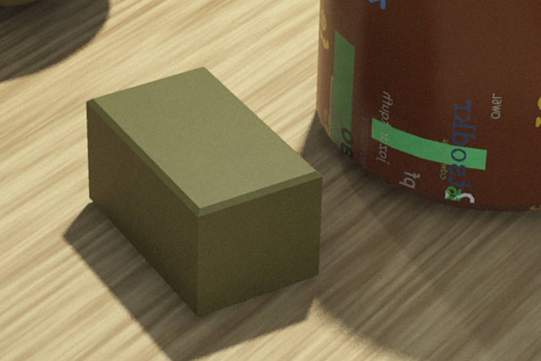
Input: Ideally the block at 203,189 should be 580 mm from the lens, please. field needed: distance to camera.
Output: 433 mm
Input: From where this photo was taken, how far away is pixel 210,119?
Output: 455 mm
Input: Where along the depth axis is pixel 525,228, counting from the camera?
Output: 471 mm
